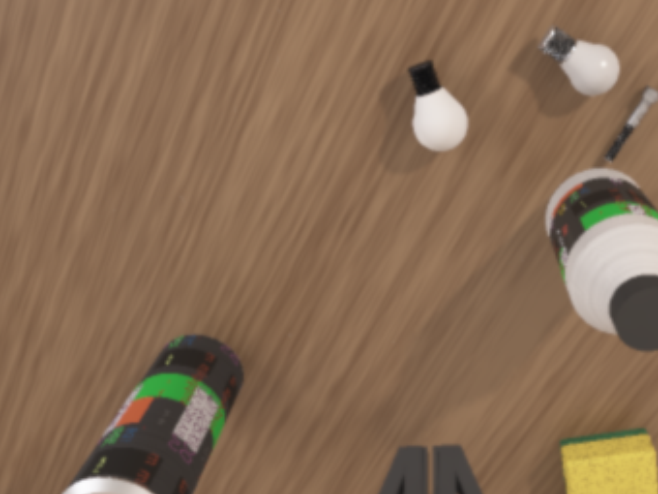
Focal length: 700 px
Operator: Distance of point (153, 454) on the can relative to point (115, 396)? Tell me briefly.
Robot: 13.9 centimeters or so.
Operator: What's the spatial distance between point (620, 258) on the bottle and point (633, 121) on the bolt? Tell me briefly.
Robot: Looks like 9.8 centimeters.
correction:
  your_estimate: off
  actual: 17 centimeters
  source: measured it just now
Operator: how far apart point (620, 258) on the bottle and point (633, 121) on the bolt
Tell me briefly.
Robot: It comes to 17 centimeters.
